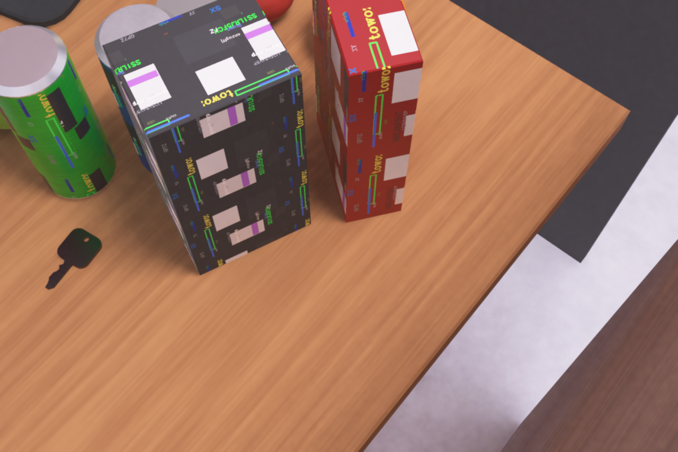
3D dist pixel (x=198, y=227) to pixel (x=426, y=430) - 93.2 cm
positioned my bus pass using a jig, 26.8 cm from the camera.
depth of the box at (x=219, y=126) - 44.1 cm
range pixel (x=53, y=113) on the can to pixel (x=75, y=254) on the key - 11.4 cm
